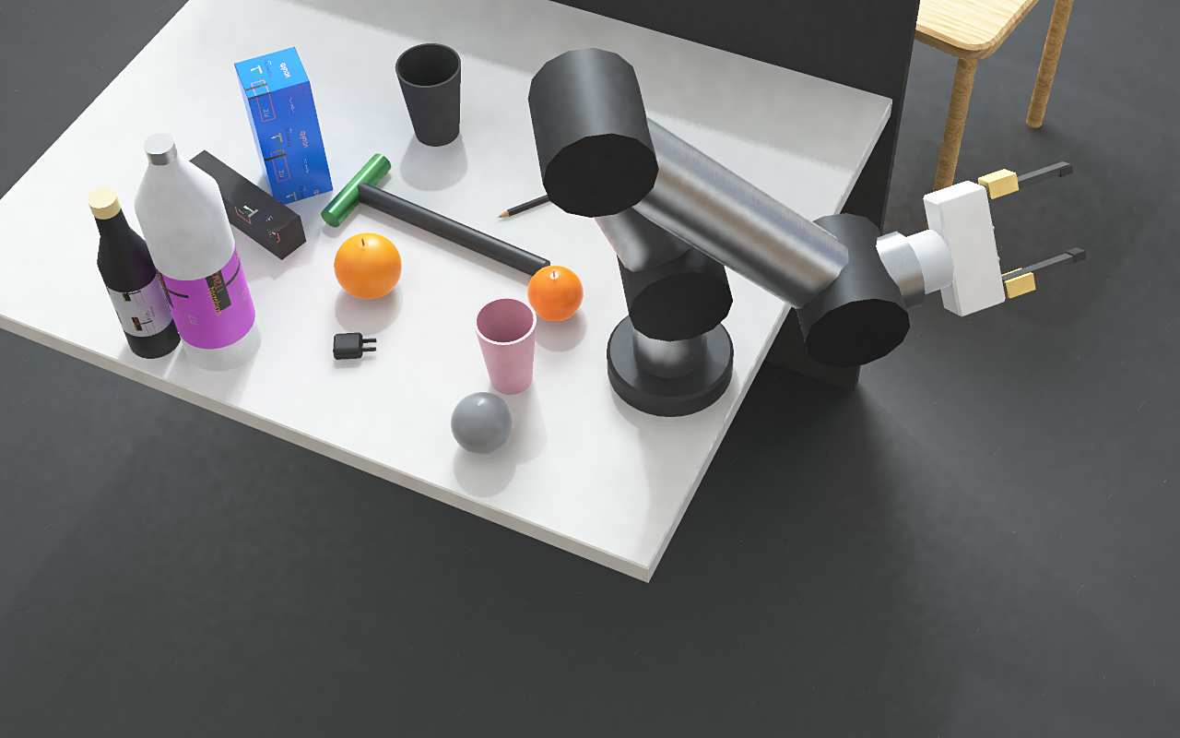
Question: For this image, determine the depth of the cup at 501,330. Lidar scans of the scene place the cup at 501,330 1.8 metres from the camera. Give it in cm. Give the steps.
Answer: Depth = 180.0 cm (given)
No estimate is needed, so the answer is 180.0 cm.
